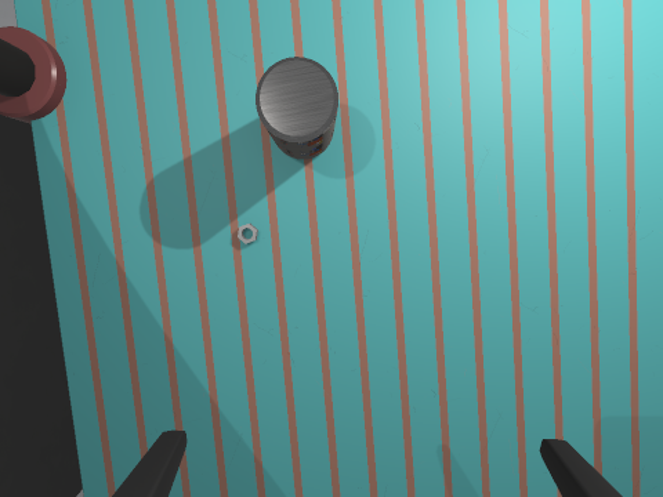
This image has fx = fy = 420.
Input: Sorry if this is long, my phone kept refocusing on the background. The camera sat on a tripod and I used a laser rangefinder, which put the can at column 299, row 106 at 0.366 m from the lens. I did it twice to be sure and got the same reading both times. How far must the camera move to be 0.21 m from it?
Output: 0.156 m
